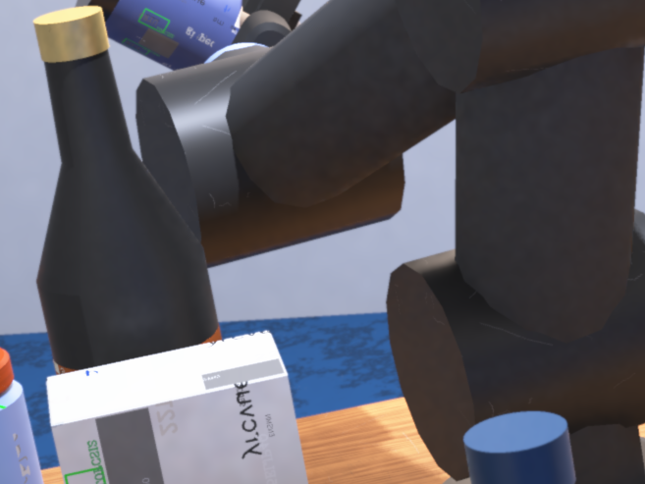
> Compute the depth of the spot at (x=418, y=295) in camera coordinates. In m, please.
1.106 m
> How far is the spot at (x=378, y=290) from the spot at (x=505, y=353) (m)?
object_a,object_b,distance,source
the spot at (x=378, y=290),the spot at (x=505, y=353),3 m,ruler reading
3 m
